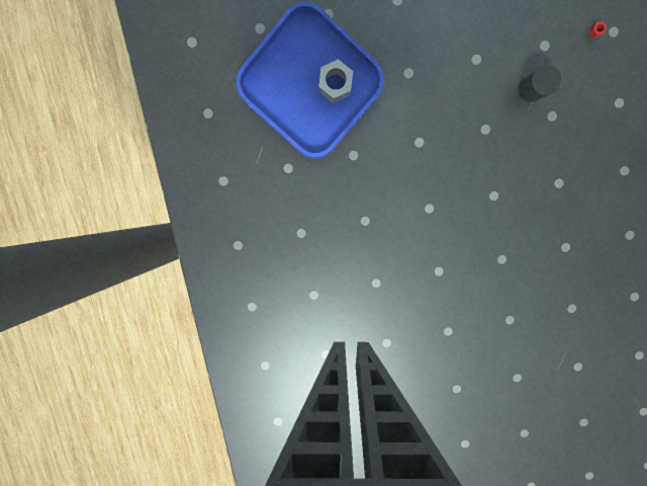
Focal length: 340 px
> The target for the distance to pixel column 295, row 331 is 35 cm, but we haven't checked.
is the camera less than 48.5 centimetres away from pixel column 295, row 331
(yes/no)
yes
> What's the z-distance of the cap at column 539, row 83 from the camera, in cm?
26.6 centimetres
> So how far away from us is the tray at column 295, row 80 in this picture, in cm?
28 centimetres
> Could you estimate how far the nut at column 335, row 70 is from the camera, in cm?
27.1 centimetres
